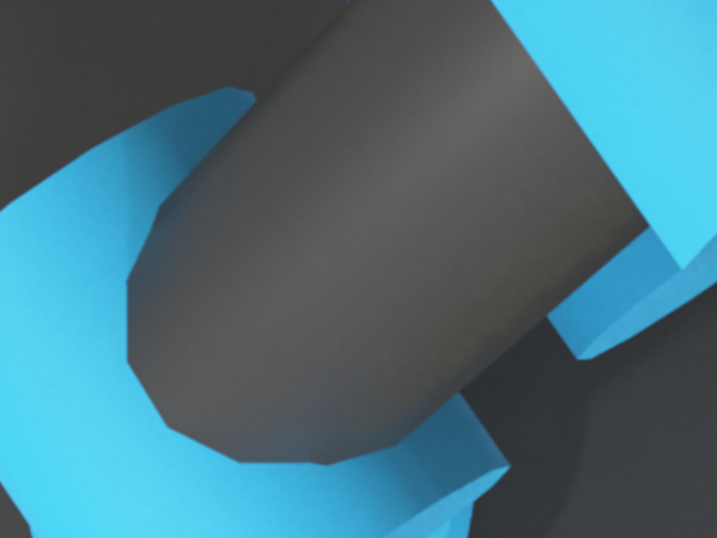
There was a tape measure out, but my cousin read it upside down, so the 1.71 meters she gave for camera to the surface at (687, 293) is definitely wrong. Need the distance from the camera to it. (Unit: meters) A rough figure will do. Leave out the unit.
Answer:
0.68
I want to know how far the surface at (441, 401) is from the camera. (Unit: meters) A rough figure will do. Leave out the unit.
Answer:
0.56
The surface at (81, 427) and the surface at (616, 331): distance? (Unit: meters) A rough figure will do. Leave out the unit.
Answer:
0.13
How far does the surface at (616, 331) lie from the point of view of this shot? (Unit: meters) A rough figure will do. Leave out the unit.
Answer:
0.66
